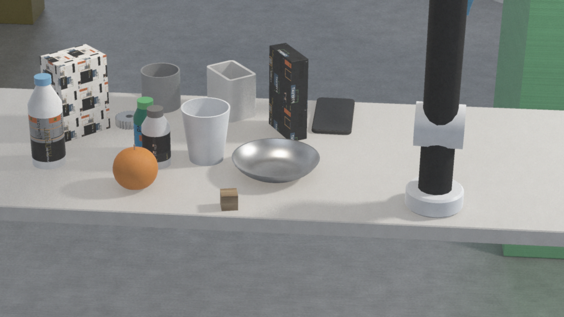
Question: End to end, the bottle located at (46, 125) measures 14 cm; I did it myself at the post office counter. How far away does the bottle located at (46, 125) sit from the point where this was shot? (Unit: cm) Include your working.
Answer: Actual size ≈ 14.0 cm (as stated)
Endpoints: (42, 73), (50, 169)
Size in the image = √((50 − 42)² + (169 − 73)²) = 96 px
Focal length ≈ 1230 px
Distance from the camera = focal length × actual size / size in the image = 1230 × 14.0 / 96 = 179.4 cm
